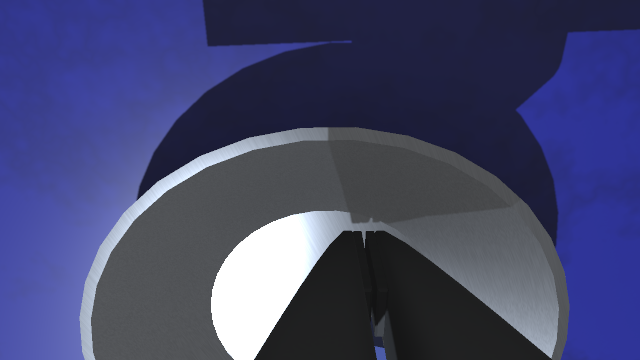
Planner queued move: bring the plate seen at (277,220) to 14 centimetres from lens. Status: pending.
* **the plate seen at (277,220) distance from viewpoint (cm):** 11.5
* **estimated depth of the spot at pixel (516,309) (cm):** 11.3
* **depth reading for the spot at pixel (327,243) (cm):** 11.9
